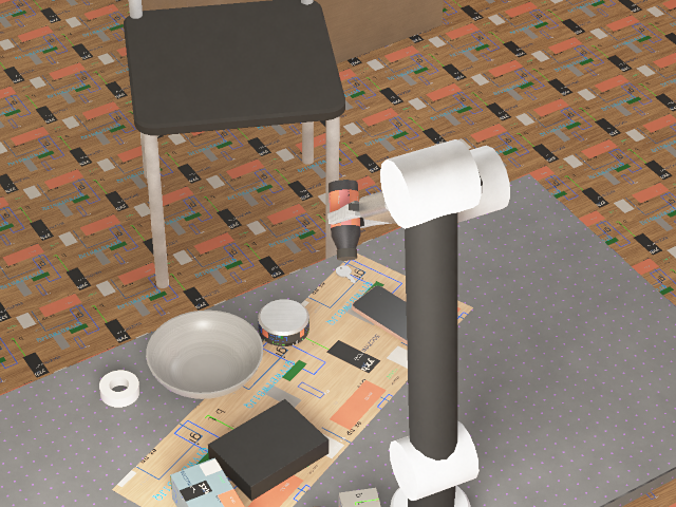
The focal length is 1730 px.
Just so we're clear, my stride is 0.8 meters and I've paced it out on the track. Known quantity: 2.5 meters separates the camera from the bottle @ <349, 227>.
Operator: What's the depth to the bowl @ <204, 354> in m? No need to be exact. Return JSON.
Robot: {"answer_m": 2.8}
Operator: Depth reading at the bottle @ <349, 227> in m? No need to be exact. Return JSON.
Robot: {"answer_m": 2.5}
